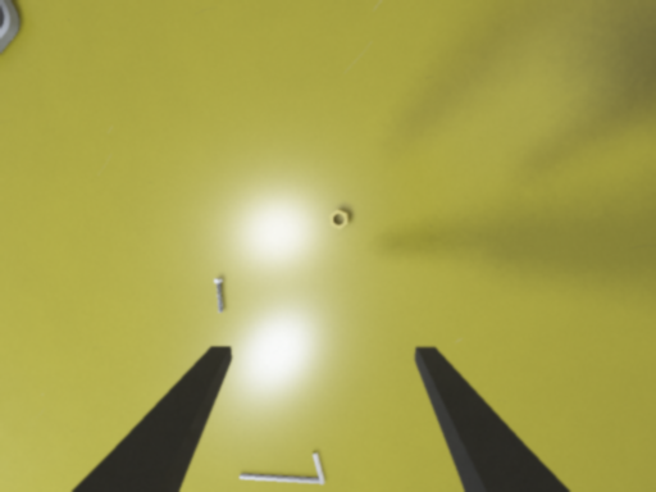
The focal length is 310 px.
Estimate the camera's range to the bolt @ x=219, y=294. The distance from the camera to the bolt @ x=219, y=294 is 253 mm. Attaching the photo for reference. 253 mm.
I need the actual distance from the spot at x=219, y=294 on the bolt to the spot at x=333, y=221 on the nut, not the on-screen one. About 115 mm.
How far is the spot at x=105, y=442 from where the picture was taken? About 338 mm.
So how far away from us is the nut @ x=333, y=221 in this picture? About 215 mm.
